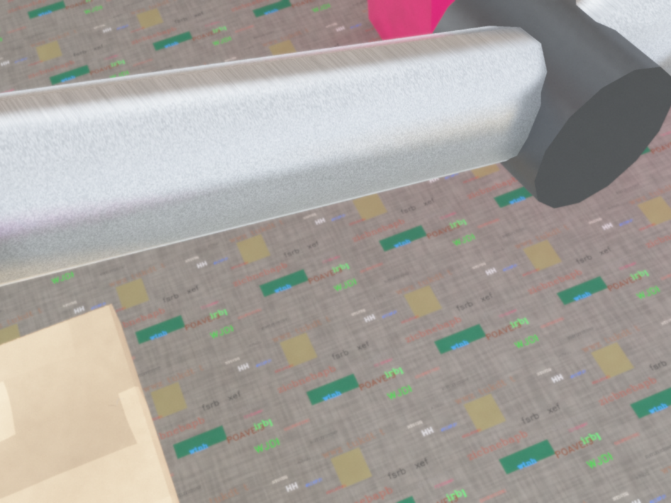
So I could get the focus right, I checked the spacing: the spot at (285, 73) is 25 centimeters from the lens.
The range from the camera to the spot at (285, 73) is 25 centimeters.
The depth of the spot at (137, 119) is 22.2 centimeters.
